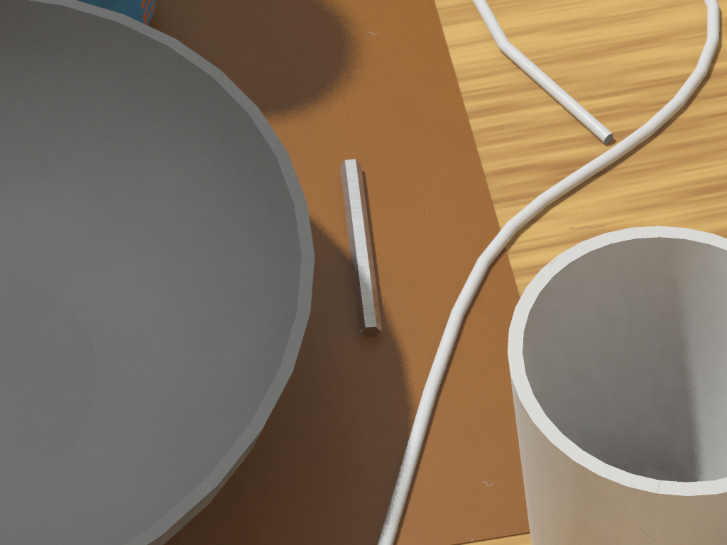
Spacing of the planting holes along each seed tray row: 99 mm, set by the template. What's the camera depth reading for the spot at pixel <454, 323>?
467 mm.
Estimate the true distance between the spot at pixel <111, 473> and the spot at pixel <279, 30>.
157 mm.
